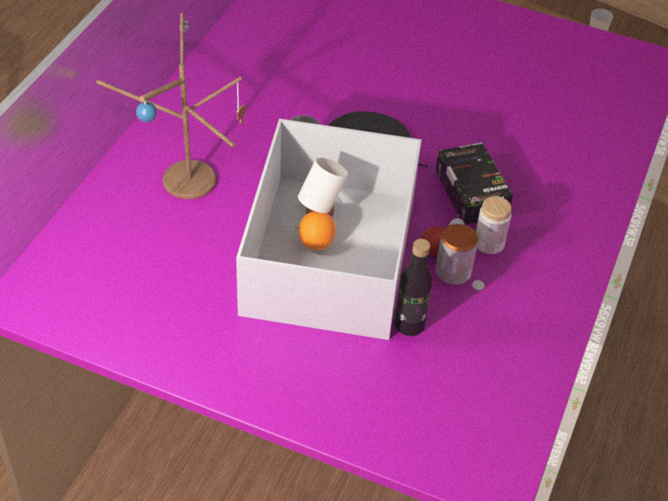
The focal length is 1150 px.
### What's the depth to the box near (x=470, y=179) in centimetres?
~245cm

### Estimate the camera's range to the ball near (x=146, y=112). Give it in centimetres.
~220cm

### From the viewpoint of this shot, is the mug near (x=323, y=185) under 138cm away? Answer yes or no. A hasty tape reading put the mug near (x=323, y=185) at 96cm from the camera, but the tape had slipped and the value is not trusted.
no

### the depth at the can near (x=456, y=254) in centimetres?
~226cm

